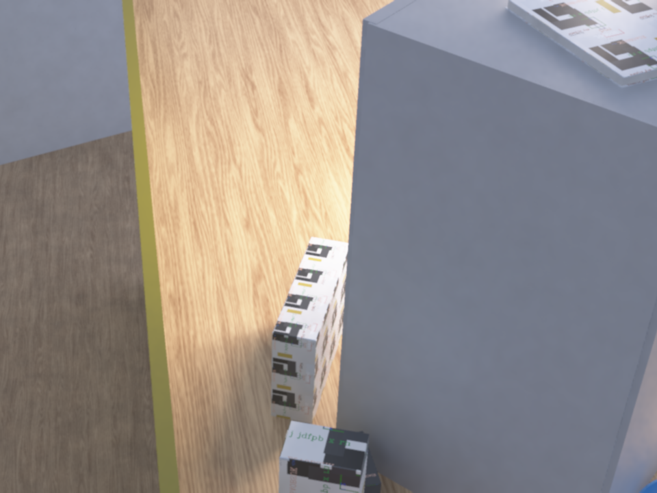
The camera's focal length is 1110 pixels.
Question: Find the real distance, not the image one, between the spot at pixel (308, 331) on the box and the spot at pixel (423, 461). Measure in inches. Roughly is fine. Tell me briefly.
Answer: ~9 inches

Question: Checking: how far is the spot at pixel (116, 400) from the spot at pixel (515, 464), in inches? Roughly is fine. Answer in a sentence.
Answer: They're about 64 inches apart.

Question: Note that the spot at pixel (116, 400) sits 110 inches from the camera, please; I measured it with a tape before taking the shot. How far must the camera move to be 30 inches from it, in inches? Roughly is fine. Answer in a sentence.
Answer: That comes to 80 inches.

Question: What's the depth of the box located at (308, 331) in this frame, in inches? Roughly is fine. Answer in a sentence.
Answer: It's 58 inches away.

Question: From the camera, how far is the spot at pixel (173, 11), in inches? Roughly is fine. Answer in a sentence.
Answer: The depth is 101 inches.

